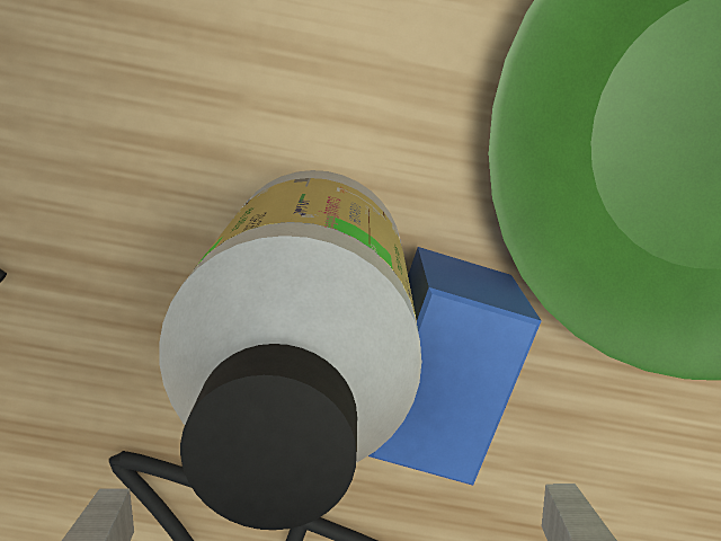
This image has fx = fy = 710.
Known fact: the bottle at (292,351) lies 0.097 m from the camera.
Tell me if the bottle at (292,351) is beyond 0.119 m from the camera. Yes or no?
No
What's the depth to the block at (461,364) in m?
0.153
